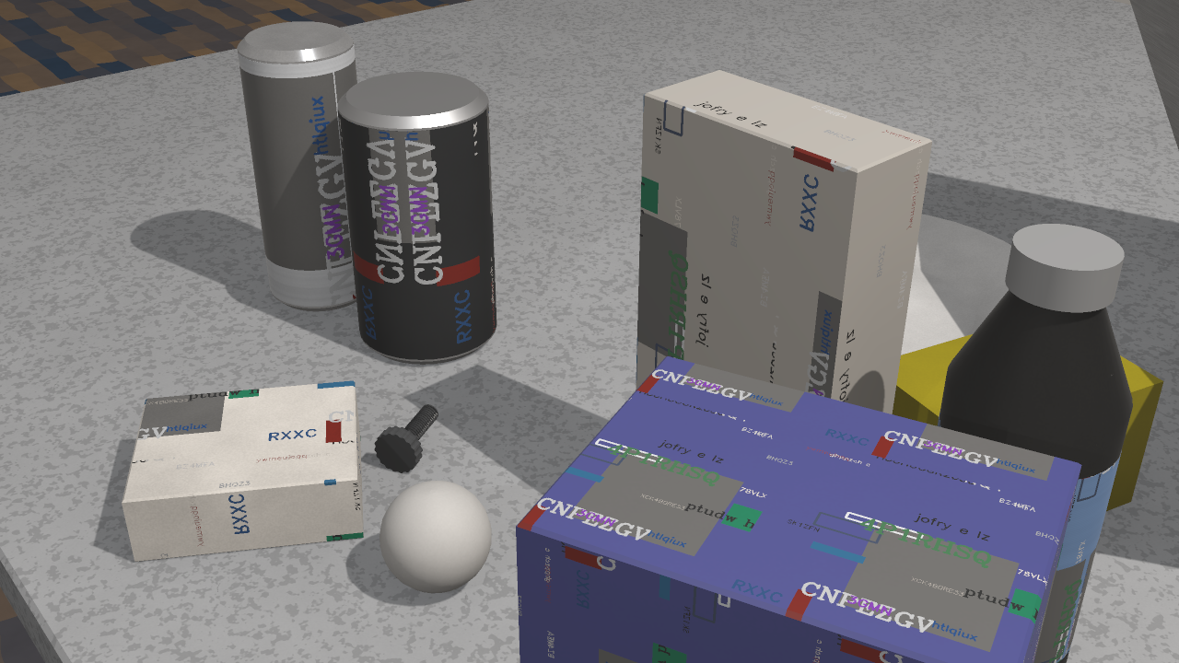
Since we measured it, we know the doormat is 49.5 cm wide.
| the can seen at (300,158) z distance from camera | 59.5 cm |
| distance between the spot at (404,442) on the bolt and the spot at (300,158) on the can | 16.1 cm |
